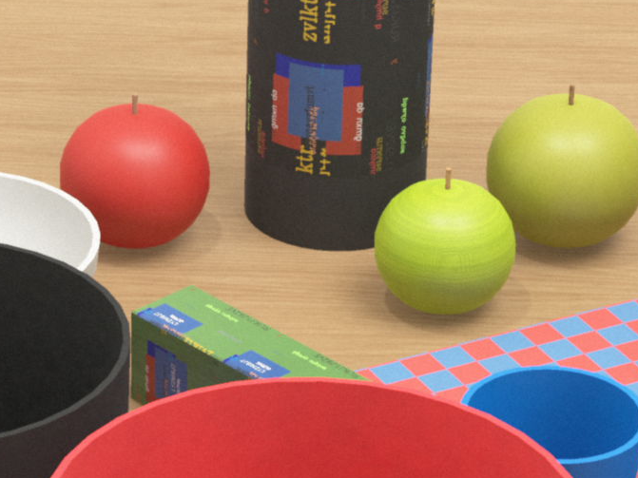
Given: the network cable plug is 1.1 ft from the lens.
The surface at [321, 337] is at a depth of 5 ft.
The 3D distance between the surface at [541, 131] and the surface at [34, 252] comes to 1 ft.
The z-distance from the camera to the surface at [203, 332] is 5 ft.
